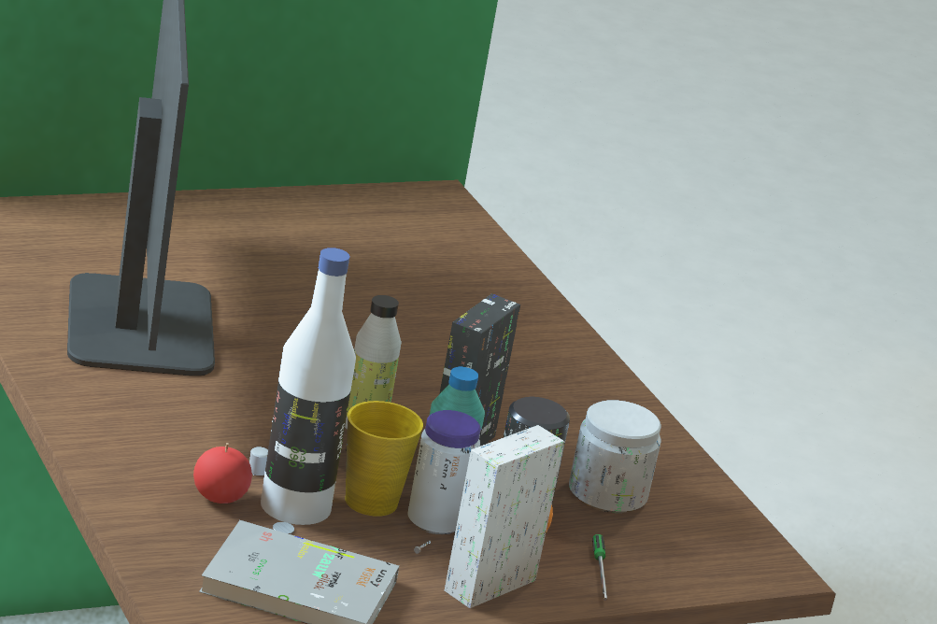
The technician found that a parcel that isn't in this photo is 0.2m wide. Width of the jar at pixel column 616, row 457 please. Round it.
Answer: About 0.1m.
